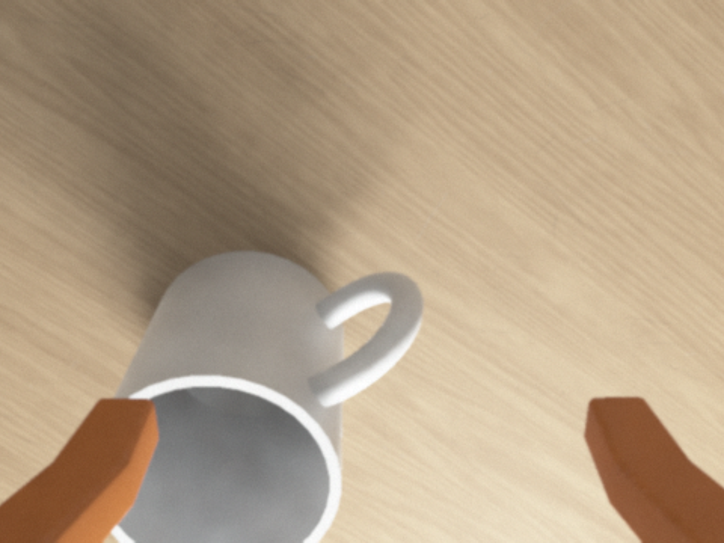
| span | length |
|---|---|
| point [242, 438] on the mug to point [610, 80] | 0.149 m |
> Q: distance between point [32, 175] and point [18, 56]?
Around 0.033 m.
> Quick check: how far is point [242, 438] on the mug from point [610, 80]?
0.149 m.
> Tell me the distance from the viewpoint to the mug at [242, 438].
Around 0.247 m.
